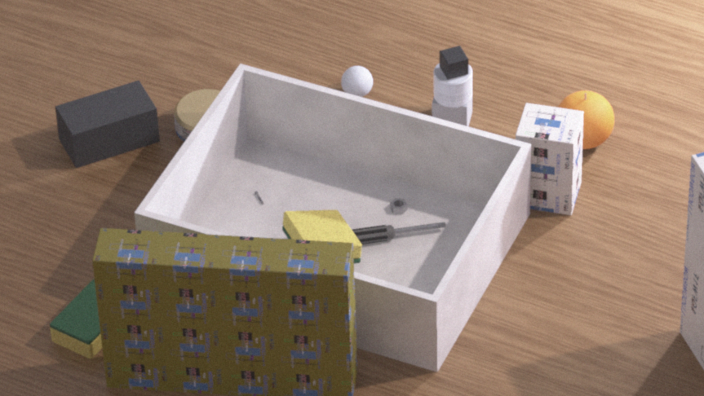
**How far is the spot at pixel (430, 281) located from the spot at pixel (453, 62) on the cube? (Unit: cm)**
~31cm

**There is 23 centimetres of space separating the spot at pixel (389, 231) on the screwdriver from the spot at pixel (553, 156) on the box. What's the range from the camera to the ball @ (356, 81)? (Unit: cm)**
~428cm

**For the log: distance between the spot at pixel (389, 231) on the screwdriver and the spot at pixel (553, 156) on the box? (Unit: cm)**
23cm

